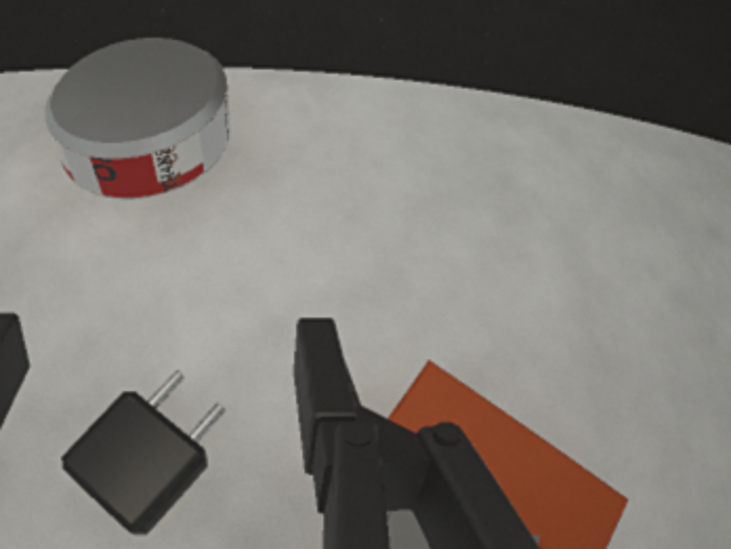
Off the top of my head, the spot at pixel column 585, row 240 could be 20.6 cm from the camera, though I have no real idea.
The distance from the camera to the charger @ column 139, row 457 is 15.9 cm.
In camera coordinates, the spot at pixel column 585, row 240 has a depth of 25.7 cm.
